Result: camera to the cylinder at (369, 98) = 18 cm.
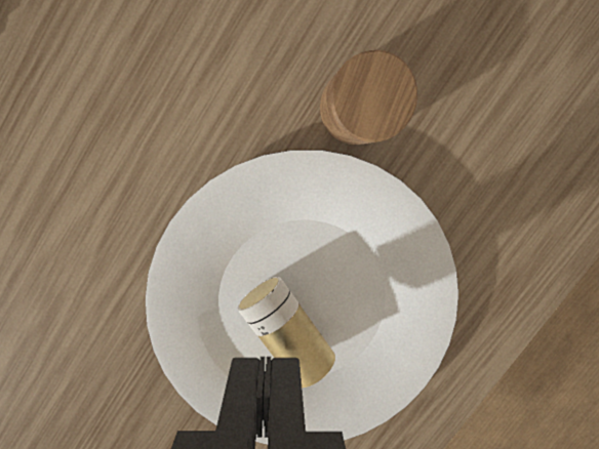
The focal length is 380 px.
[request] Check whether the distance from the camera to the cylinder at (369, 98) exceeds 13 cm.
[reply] Yep.
